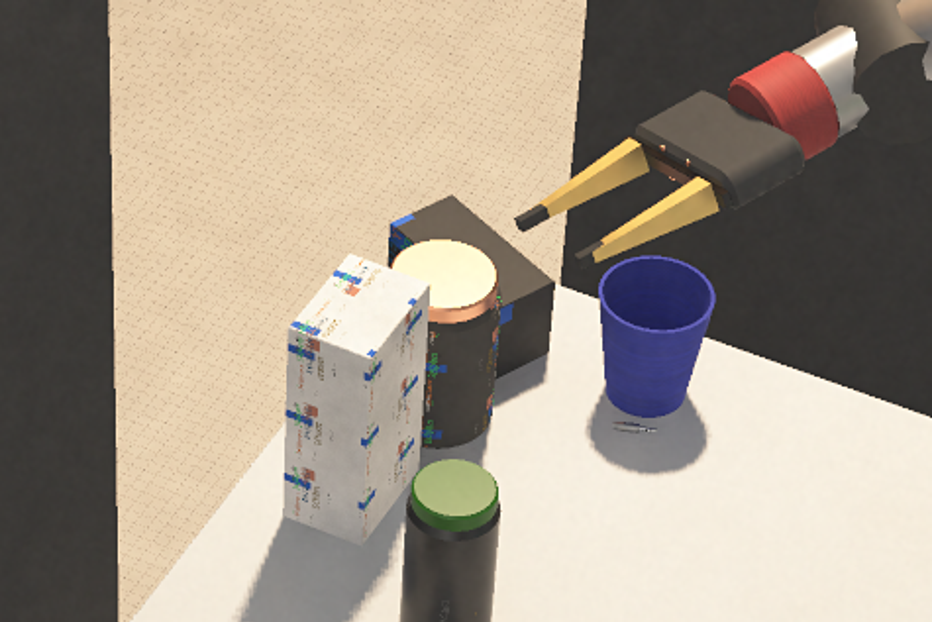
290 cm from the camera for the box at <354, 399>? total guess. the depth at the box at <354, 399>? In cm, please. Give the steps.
Physical size ≈ 21.1 cm
Opposite edges: (345, 537), (362, 259)
Size in pixels = √((362 − 345)² + (537 − 259)²) = 279 px
Focal length ≈ 3760 px
Depth = focal length × physical size / size in pixels = 3760 × 21.1 / 279 = 284.4 cm
